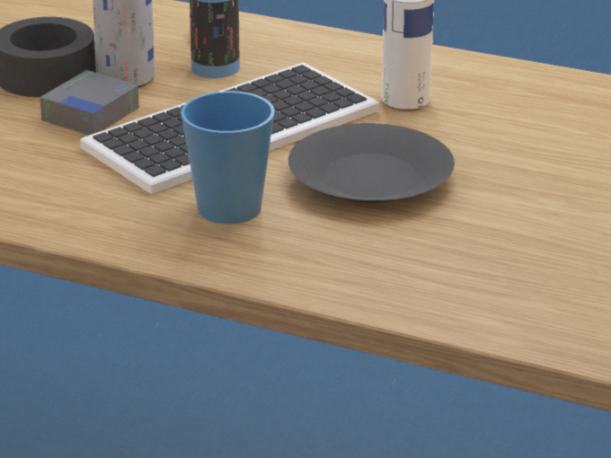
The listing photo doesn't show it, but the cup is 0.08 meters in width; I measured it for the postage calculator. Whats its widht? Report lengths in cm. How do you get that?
Physical size = 8.0 cm (from the question)
No estimate is needed, so the answer is 8.0 cm.
